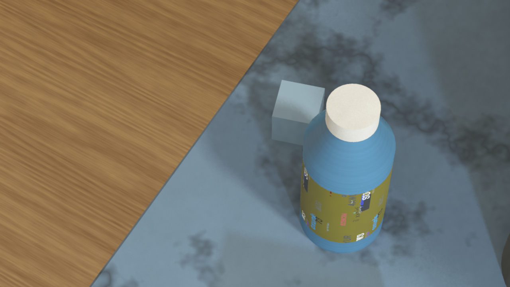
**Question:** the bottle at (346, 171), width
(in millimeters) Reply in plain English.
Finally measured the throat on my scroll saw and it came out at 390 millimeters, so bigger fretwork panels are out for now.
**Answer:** Around 52 millimeters, I'd say.

